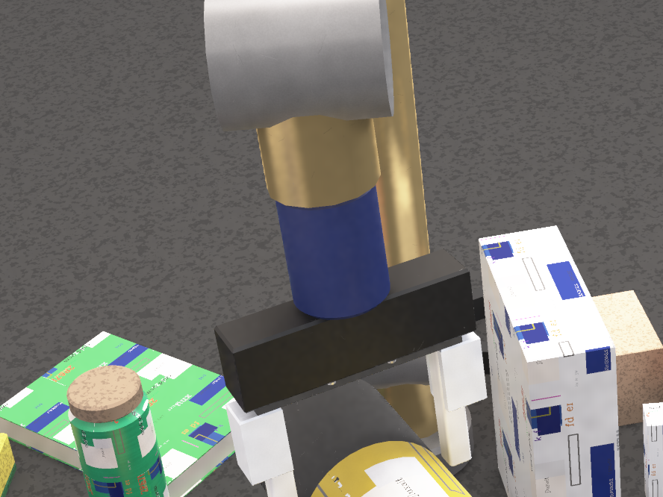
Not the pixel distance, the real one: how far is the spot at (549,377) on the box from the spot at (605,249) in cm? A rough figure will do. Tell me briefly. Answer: My estimate is 52 centimetres.
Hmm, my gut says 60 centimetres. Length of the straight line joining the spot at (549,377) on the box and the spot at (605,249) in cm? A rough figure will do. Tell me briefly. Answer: About 52 centimetres.
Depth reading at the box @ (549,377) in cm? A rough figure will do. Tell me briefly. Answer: I'd say 106 centimetres.
